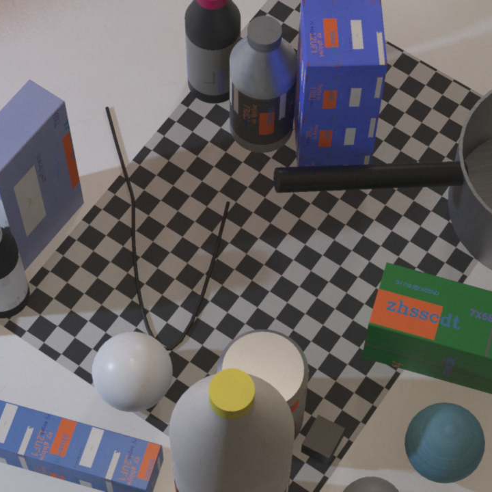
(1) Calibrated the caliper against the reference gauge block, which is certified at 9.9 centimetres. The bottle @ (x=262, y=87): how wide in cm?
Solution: 6
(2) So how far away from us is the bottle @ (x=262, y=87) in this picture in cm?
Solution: 130
